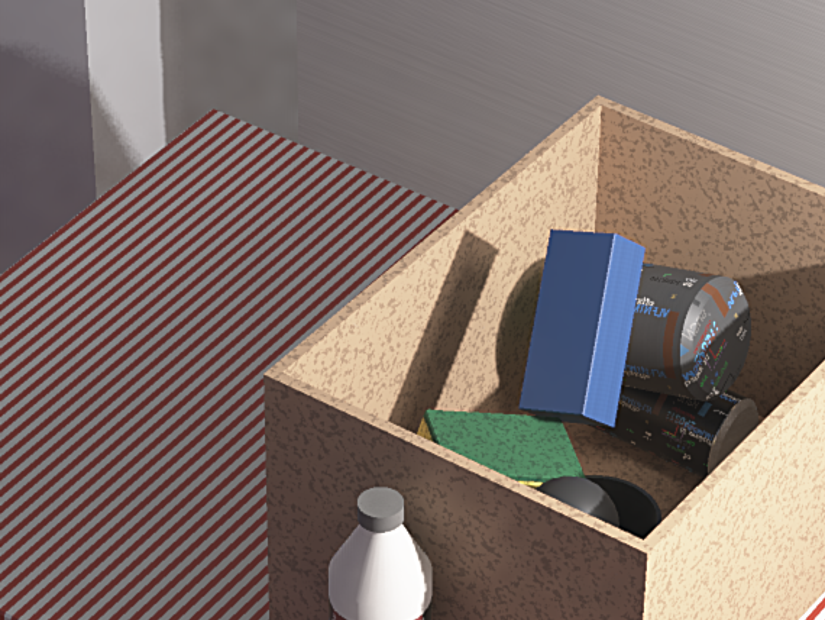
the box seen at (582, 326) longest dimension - 0.4 feet.
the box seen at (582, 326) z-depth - 7.9 feet.
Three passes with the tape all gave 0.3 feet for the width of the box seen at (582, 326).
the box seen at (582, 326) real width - 0.3 feet.
